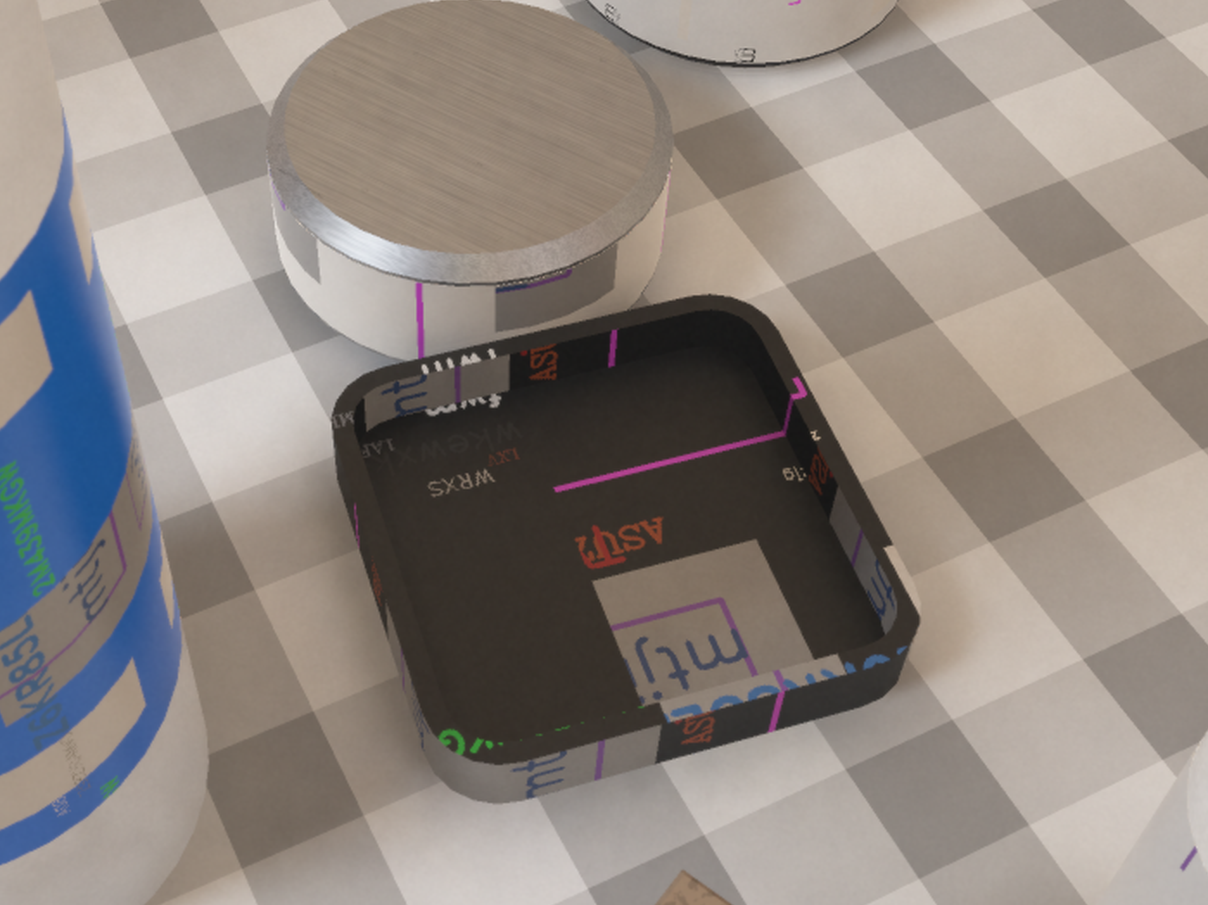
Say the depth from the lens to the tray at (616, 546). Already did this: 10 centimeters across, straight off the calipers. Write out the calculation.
Real size = 10.0 cm, as given
Edges: (377, 604), (853, 473)
Size in the image = √((853 − 377)² + (604 − 473)²) = 494 px
Focal length ≈ 1850 px
Depth = focal length × real size ÷ size in the image = 1850 × 10.0 ÷ 494 = 37.4 cm
